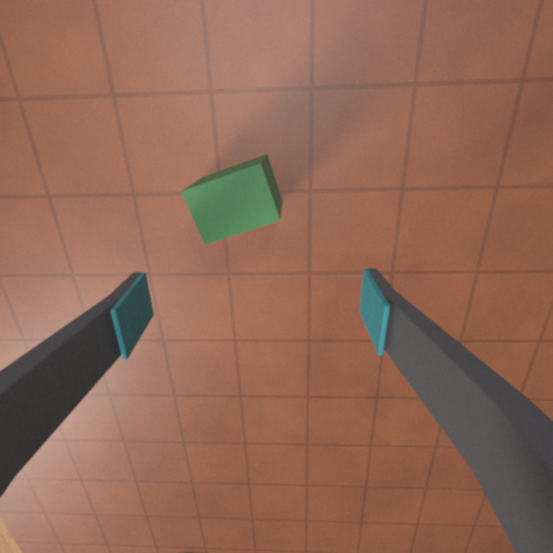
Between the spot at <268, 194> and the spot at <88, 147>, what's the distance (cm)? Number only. 11.1
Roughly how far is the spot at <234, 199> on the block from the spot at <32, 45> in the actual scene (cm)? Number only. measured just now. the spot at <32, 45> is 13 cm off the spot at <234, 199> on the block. 13
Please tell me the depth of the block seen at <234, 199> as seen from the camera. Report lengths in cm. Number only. 15.9
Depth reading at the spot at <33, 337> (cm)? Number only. 24.8
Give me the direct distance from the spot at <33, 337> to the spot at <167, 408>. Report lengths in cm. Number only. 11
